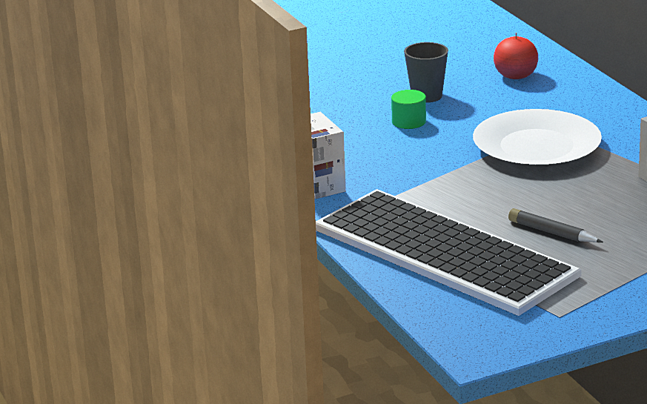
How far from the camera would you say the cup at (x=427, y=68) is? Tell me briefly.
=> The distance from the camera to the cup at (x=427, y=68) is 2.95 m.
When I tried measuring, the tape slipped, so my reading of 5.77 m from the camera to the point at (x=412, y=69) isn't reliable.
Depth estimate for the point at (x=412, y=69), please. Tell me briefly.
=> In camera coordinates, the point at (x=412, y=69) has a depth of 2.97 m.
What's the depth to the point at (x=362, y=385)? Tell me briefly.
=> The z-distance from the camera to the point at (x=362, y=385) is 3.85 m.
